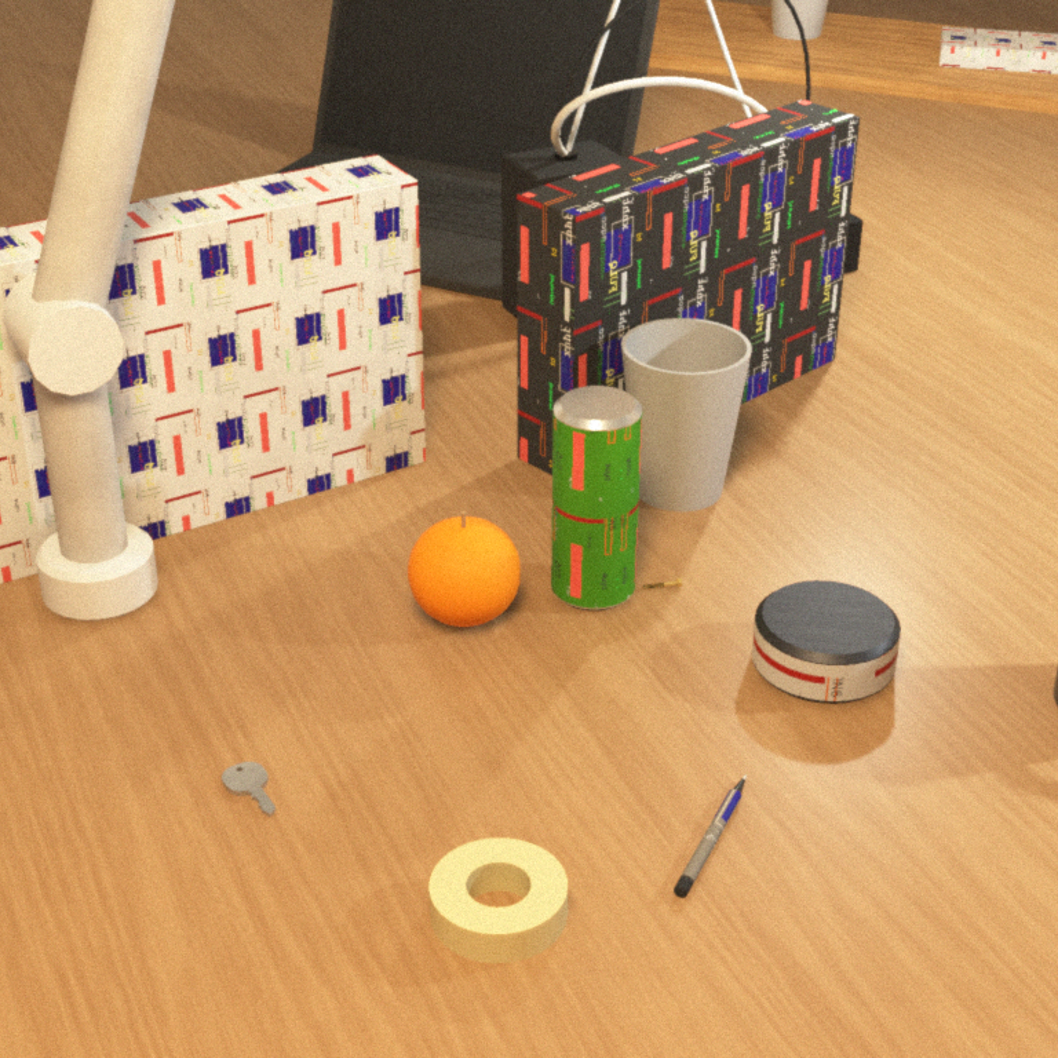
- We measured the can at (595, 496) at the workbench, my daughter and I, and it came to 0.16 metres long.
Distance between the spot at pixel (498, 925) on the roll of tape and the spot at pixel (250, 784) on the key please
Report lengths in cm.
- 20.8 cm.
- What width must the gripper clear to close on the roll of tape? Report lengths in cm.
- 7.5 cm.
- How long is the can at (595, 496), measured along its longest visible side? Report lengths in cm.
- 16 cm.
